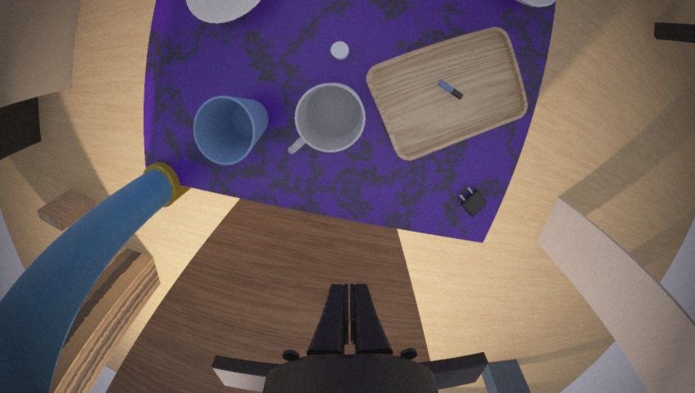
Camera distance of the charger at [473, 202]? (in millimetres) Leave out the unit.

436

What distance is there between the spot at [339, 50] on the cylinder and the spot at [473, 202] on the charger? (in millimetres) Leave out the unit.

332

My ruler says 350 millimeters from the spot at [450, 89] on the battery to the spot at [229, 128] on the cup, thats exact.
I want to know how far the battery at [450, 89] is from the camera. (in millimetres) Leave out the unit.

365

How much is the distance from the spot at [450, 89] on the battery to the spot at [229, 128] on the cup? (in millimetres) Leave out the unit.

350

